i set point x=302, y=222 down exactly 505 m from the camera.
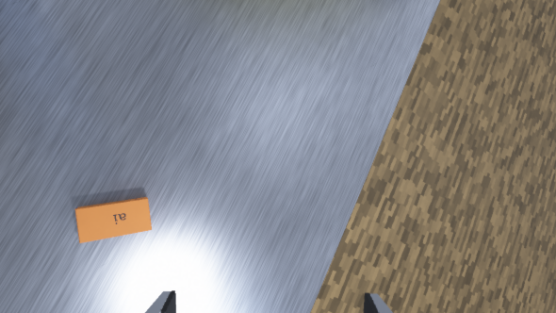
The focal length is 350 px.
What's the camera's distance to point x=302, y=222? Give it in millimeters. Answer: I think there's been a mix-up: it looks like 505 millimeters, not 505 m.
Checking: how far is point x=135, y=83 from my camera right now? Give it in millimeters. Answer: approx. 421 millimeters
